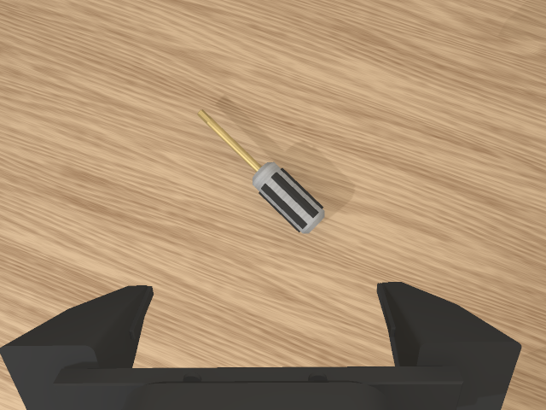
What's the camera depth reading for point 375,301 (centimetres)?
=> 30 centimeters
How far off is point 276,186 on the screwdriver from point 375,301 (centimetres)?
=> 10.7 centimeters
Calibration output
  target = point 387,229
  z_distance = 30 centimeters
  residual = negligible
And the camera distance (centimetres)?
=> 30 centimeters
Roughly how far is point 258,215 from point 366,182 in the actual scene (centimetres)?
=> 8 centimeters
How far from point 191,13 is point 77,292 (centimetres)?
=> 22.3 centimeters
